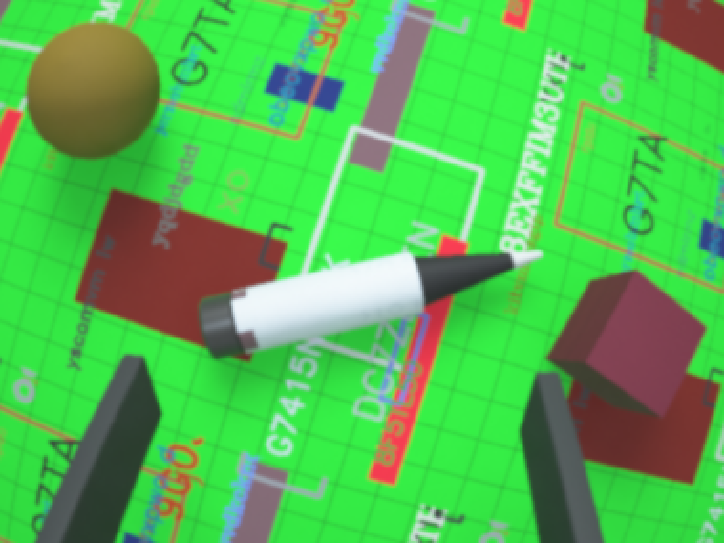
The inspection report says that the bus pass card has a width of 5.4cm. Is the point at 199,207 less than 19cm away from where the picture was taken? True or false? True
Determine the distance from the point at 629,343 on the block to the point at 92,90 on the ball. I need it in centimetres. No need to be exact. Roughly 15cm
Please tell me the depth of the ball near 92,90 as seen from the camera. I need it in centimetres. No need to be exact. Roughly 13cm
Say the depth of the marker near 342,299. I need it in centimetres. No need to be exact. Roughly 14cm
